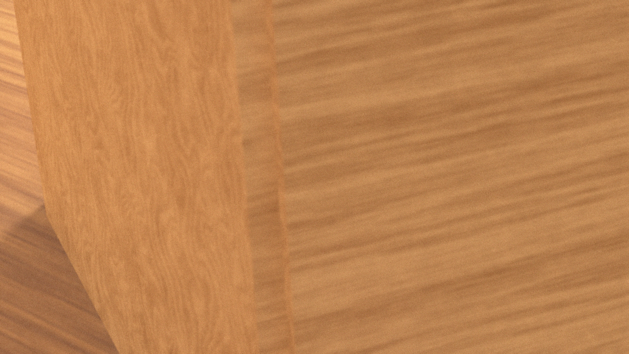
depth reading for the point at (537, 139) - 10.2in
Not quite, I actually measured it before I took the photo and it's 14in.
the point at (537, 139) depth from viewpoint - 14in
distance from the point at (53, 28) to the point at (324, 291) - 8.9in
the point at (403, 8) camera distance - 12.8in
